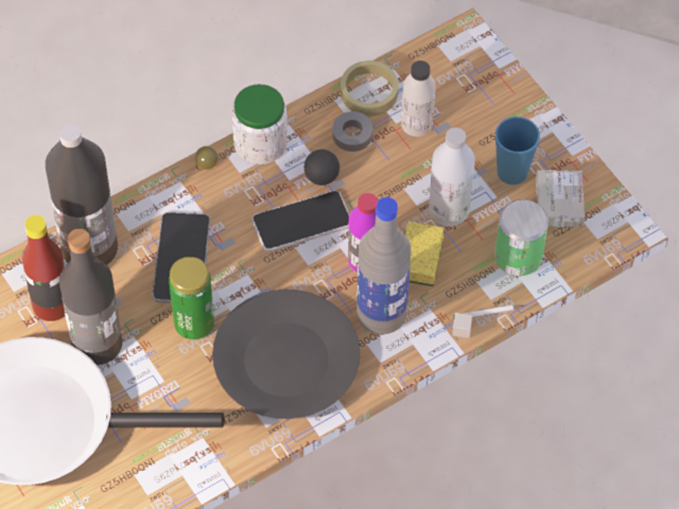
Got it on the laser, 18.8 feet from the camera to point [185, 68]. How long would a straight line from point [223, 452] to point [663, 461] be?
4.7 feet

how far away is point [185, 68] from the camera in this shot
18.8 feet

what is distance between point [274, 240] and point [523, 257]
1.6 feet

